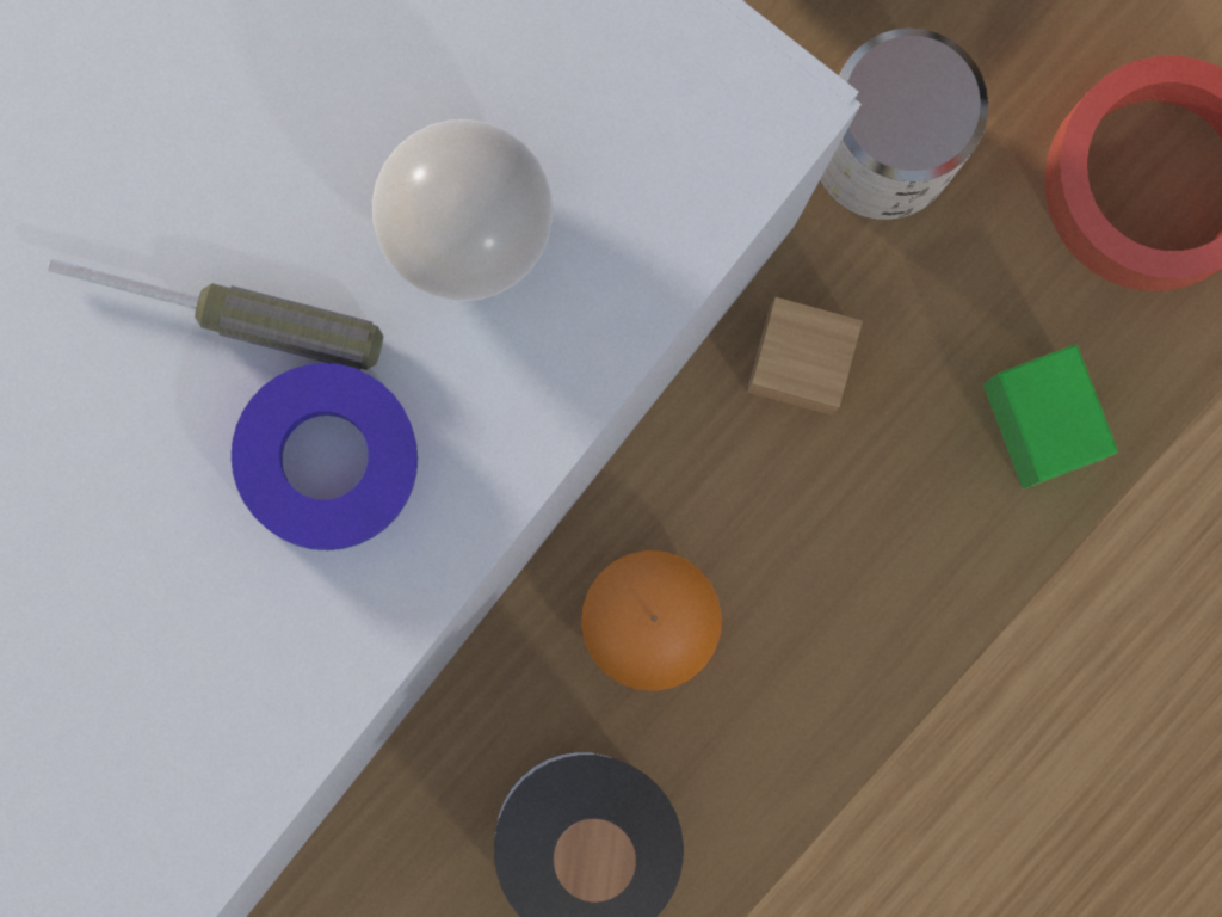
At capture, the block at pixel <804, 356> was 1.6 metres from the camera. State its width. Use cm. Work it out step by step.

Depth ≈ 160.0 cm (as stated)
Edges: (759, 344), (849, 368)
Size in pixels = sqrt((849 - 759)^2 + (368 - 344)^2) = 93 px
Focal length ≈ 3610 px
Physical size = depth * size in pixels / focal length = 160.0 * 93 / 3610 = 4.1 cm
